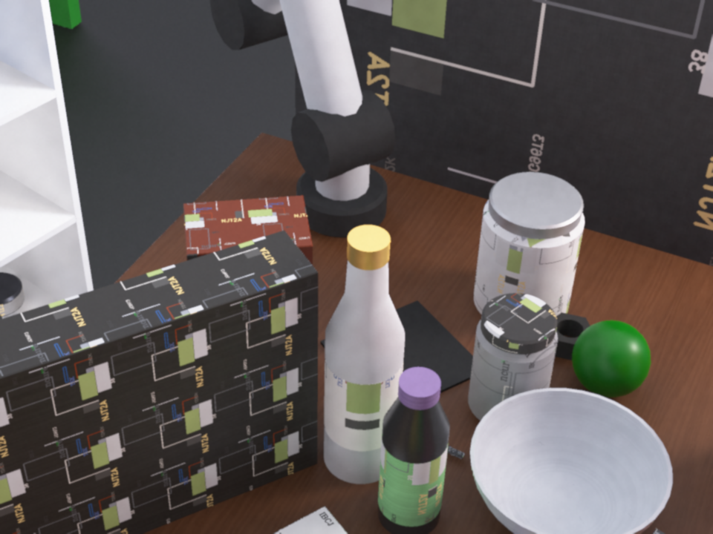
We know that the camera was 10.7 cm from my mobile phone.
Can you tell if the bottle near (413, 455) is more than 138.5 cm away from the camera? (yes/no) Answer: No.
